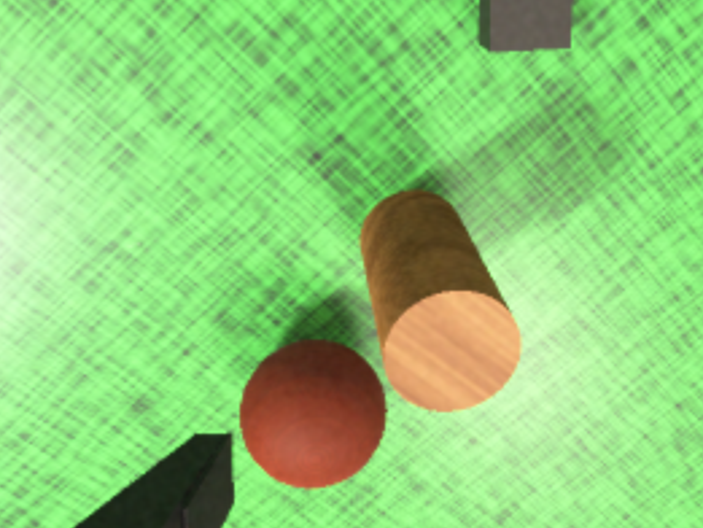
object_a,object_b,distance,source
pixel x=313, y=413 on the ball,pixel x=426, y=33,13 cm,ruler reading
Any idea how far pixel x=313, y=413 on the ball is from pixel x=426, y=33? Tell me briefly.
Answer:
I'll go with the given 13 cm.
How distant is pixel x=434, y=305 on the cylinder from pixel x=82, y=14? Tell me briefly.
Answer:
14.2 cm
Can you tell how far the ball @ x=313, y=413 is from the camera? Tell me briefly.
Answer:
25.6 cm.
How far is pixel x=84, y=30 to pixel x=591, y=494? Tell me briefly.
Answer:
27.6 cm
